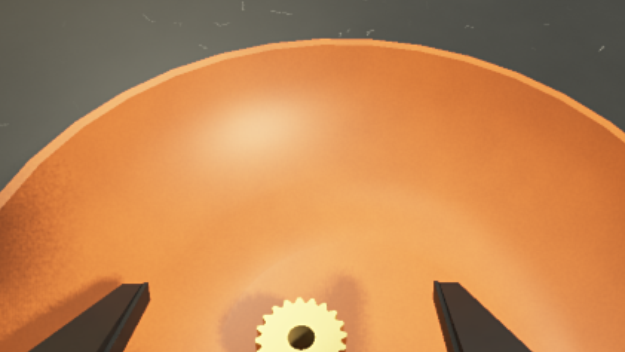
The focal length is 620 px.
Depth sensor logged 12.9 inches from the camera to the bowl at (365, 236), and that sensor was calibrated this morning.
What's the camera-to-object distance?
12.9 inches
